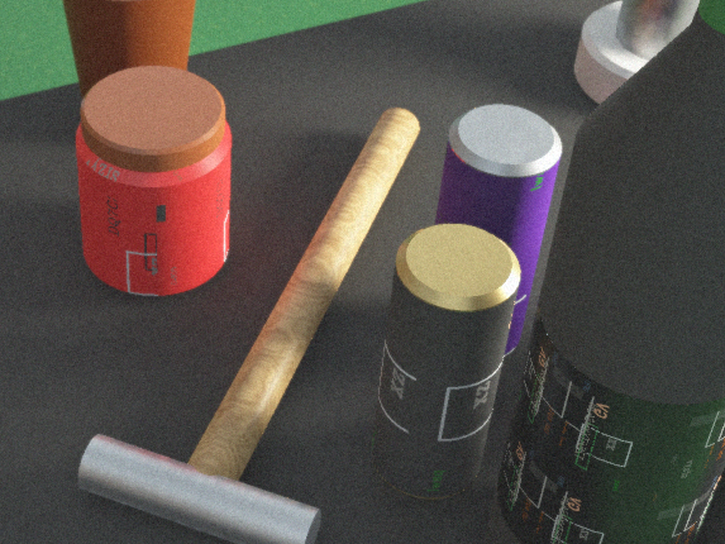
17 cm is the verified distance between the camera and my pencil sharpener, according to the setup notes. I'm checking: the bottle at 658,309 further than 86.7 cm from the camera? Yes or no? no
